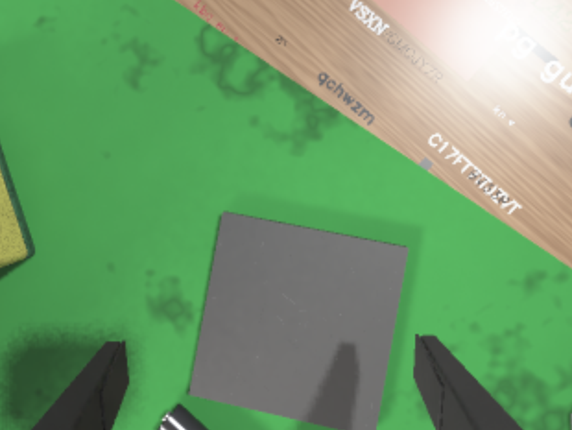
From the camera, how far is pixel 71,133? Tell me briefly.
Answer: Roughly 23.7cm.
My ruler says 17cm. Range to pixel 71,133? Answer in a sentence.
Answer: It's 17cm.
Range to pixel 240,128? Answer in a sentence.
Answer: The camera is 16.7cm from pixel 240,128.
